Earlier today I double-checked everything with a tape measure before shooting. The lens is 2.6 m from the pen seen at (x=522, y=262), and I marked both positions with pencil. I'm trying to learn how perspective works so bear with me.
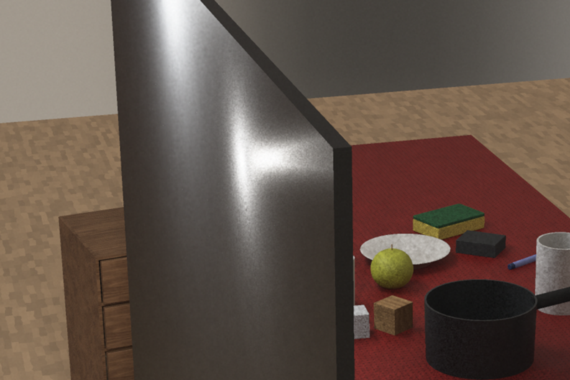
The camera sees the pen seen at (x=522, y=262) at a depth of 2.6 m.
